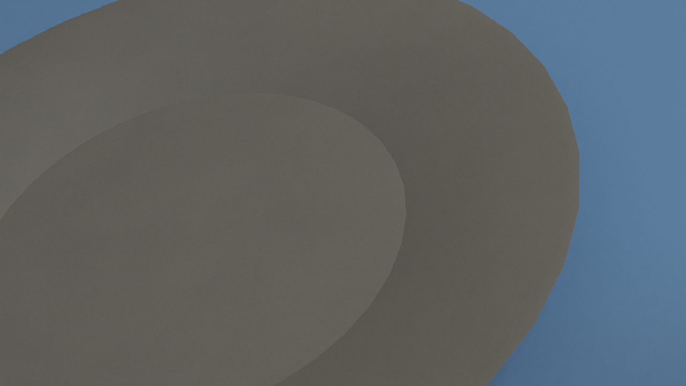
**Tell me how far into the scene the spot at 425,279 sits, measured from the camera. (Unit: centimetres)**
Maybe 27.9 cm.

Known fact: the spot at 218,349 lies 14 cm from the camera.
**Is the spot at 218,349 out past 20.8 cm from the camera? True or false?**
false

